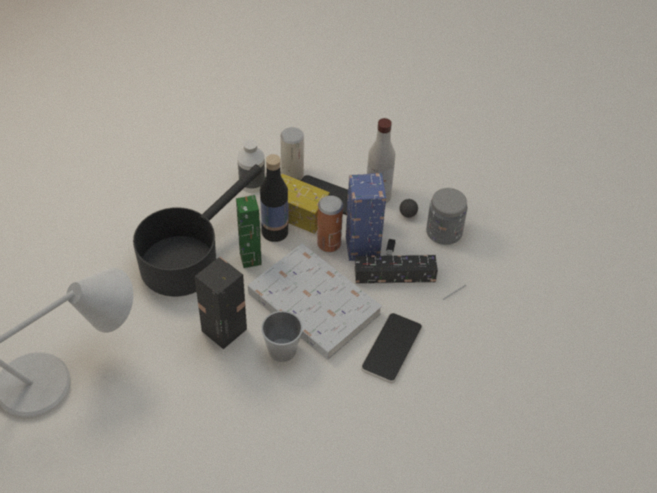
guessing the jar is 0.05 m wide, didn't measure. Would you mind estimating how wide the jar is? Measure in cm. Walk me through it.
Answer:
Distance ~ 217.8 cm
Opposite edges: (428, 213), (464, 219)
Apparent span = sqrt((464 - 428)**2 + (219 - 213)**2) = 36 px
Focal length ~ 1010 px
Real span = distance * apparent span / focal length = 217.8 * 36 / 1010 = 7.8 cm
